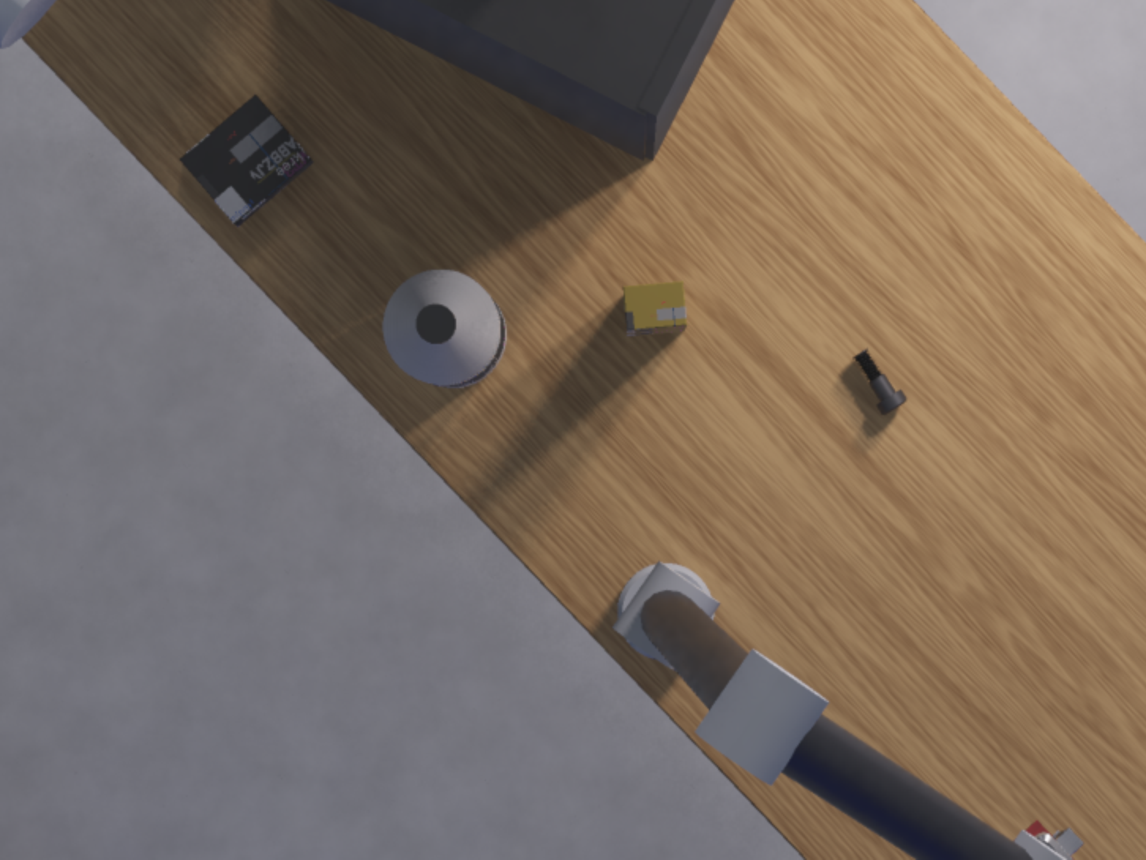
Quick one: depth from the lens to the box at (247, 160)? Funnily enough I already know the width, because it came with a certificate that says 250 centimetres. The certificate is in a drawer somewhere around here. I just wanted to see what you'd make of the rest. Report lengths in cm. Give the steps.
250 centimetres can't be right, so I'll go by the picture.
Actual size ~ 8.1 cm
Opposite edges: (209, 192), (285, 128)
Apparent size = sqrt((285 - 209)**2 + (192 - 128)**2) = 99 px
Focal length ~ 4220 px
Depth = focal length * actual size / apparent size = 4220 * 8.1 / 99 = 345.3 cm
